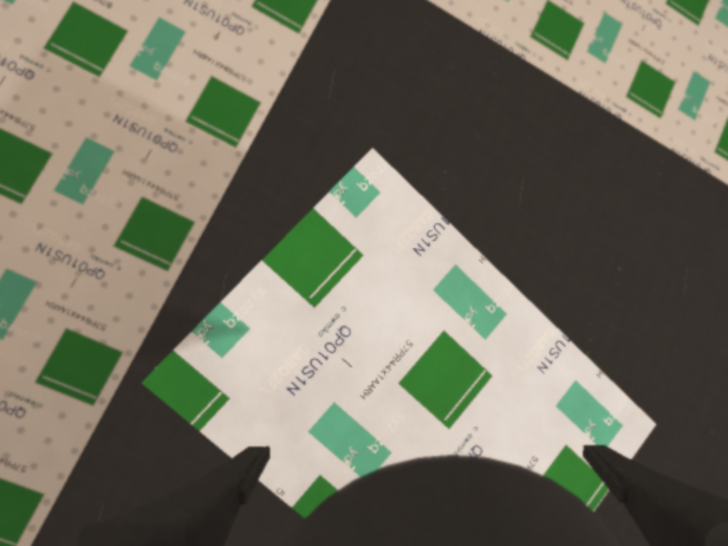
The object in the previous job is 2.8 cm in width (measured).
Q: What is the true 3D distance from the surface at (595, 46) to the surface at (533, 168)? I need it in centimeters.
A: 117.9 cm
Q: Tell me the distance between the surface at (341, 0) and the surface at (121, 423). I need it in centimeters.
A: 31 cm
